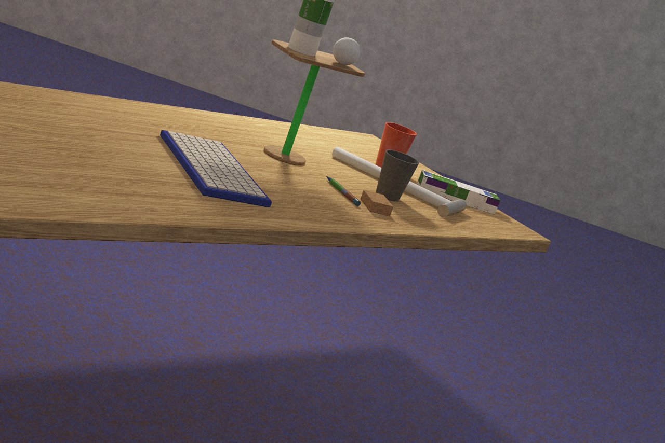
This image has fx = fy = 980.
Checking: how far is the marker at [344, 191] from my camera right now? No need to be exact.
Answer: about 2 m
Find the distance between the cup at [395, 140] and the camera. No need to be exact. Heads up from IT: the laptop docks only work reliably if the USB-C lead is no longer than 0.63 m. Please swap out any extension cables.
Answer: about 2.2 m
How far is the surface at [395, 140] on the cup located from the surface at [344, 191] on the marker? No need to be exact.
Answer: about 0.3 m
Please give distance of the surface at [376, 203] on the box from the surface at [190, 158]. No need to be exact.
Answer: about 0.4 m
